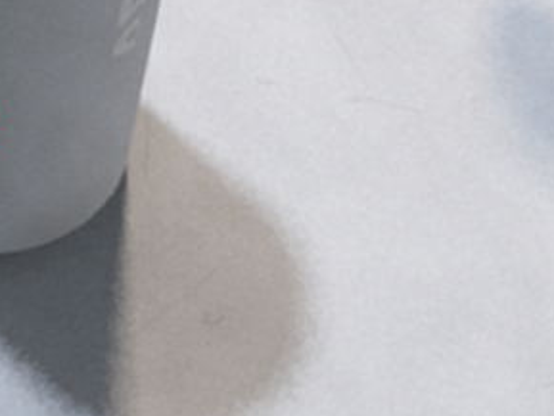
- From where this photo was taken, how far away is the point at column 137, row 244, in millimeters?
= 368
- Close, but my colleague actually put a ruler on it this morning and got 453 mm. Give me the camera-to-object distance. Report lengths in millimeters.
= 453
